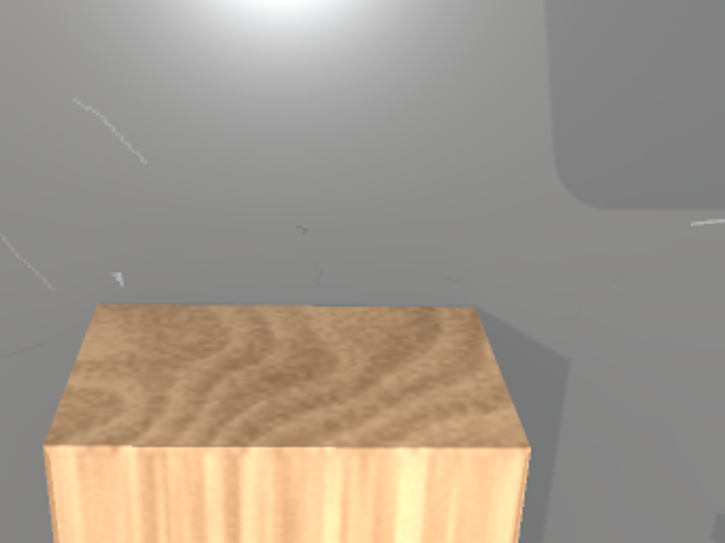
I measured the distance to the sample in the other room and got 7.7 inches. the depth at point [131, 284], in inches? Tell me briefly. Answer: 4.6 inches or so.
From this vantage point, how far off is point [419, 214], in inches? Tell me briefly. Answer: Close to 4.5 inches.
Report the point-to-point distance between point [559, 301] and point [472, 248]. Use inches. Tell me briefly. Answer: Just about 0.5 inches.
